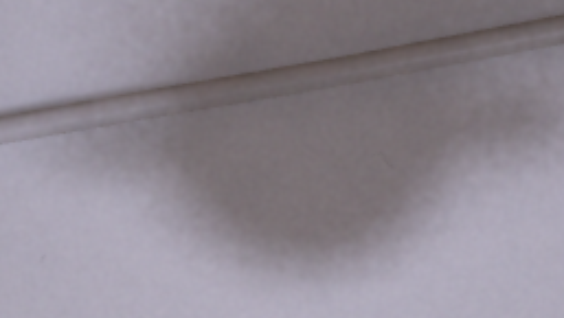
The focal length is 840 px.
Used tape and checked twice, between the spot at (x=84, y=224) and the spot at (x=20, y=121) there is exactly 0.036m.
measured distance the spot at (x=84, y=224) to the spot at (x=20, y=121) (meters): 0.036
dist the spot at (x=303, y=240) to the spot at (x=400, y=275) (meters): 0.031
